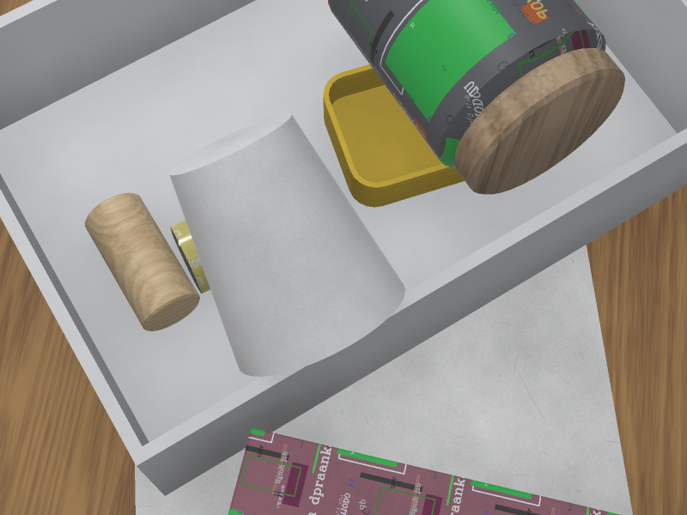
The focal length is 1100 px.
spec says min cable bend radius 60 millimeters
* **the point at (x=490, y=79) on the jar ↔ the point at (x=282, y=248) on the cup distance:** 108 millimeters
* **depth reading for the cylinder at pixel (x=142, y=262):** 476 millimeters
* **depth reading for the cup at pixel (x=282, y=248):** 395 millimeters
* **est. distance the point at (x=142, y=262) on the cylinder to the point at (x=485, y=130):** 159 millimeters
